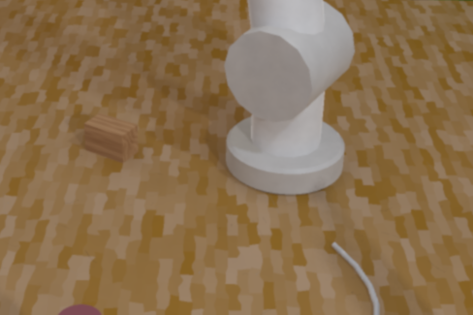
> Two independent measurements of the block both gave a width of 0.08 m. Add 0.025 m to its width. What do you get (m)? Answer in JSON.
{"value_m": 0.105}
